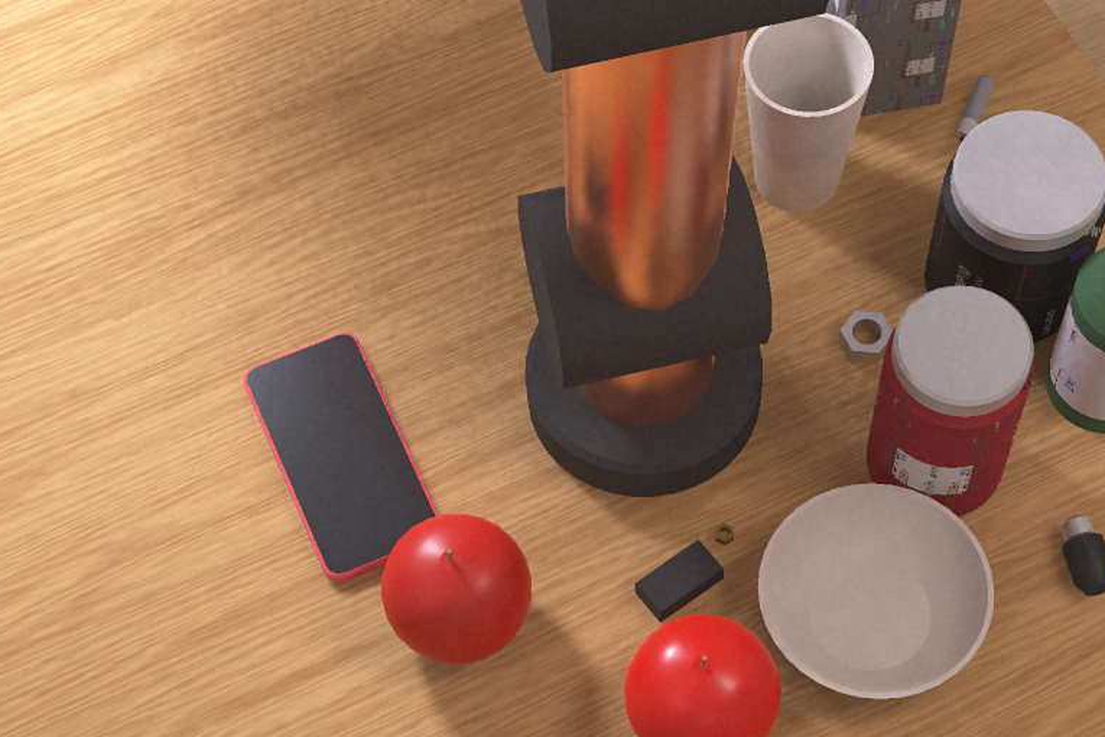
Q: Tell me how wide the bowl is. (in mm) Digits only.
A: 120
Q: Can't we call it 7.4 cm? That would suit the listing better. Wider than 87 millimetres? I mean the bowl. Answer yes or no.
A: yes
